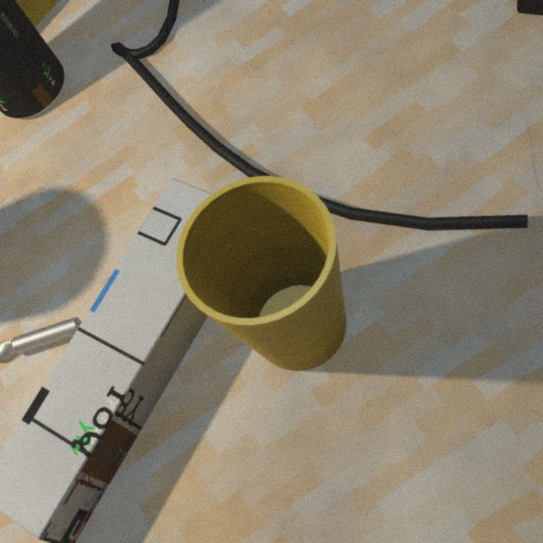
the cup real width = 6.8 cm
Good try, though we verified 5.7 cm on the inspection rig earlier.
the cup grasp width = 5.7 cm
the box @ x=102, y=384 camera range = 35.8 cm
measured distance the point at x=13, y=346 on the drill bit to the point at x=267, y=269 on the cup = 13.2 cm
